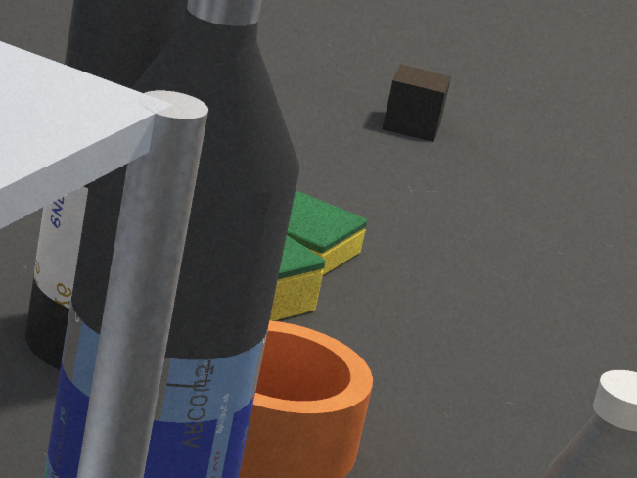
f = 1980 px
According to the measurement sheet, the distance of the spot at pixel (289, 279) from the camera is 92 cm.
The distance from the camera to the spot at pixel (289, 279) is 92 cm.
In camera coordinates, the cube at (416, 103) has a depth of 117 cm.
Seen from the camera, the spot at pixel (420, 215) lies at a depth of 107 cm.
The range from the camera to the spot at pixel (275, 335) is 84 cm.
